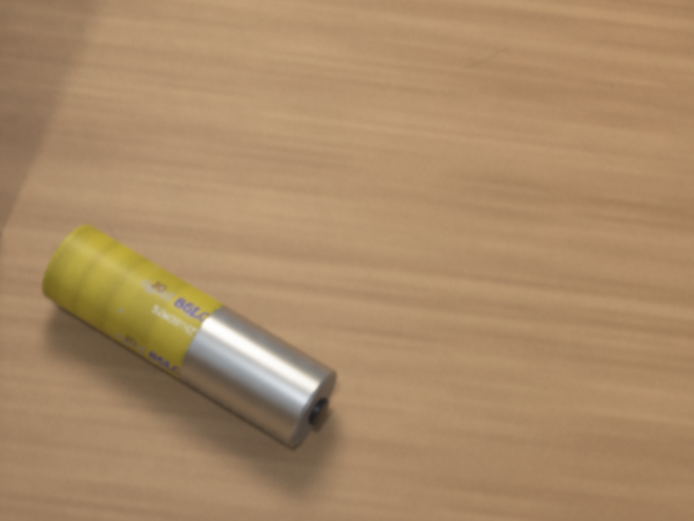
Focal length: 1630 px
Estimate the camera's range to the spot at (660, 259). About 29.1 centimeters.
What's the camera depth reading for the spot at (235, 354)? It's roughly 26.1 centimeters from the lens.
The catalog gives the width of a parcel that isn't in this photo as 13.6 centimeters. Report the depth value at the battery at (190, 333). About 26.3 centimeters.
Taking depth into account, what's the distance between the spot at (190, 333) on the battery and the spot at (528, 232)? My estimate is 6.7 centimeters.
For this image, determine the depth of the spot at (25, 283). Depth: 28.1 centimeters.
